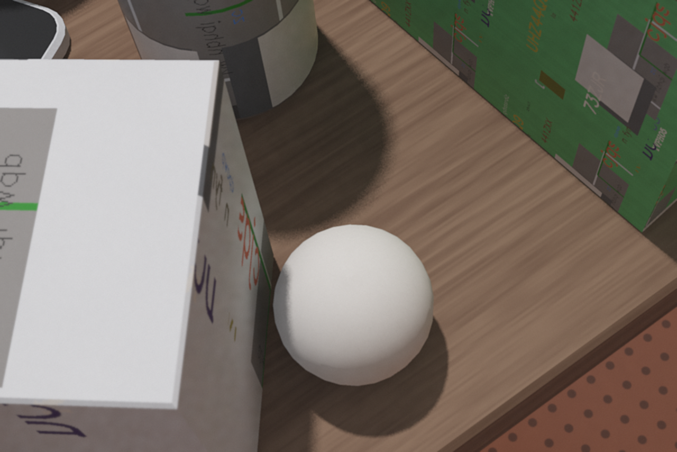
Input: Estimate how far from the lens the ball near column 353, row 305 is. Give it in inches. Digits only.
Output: 9.3
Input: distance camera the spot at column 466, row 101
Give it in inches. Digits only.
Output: 12
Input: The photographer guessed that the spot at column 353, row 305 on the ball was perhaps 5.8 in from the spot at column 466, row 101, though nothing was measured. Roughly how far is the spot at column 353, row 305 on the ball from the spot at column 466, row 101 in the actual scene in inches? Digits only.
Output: 3.7
